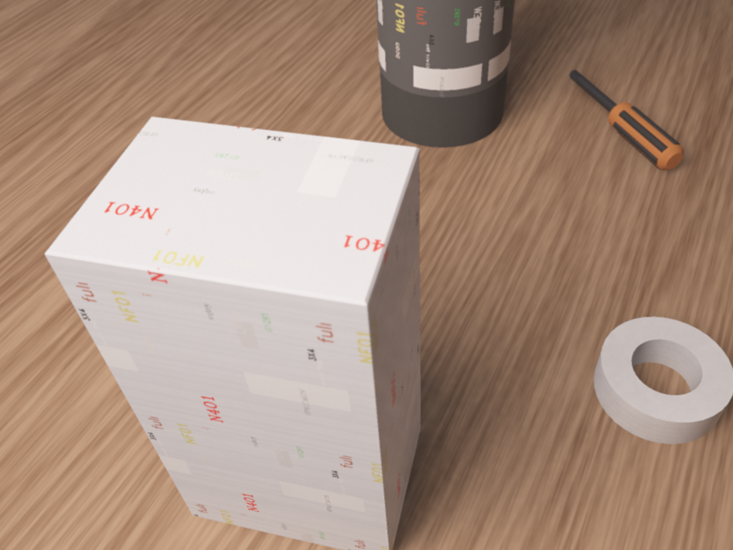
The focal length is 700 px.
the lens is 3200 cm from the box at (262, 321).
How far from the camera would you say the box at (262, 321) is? That 3200 cm doesn't fit this picture. I'd estimate 18.8 cm.
